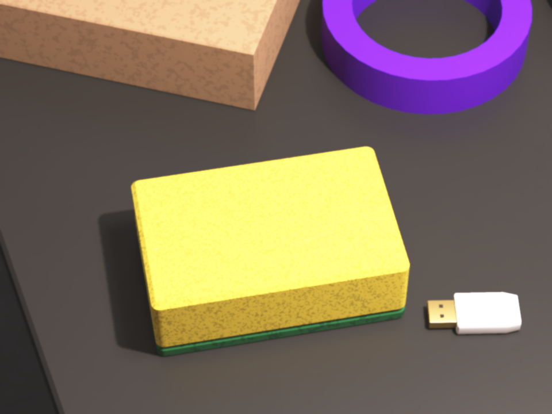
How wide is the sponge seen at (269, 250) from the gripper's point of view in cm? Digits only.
7.9
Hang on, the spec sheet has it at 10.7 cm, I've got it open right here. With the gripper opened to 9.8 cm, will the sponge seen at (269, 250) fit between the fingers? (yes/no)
No
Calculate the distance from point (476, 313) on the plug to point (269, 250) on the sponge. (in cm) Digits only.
13
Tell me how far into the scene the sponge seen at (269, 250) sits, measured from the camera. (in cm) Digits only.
84.9
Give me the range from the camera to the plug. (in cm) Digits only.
87
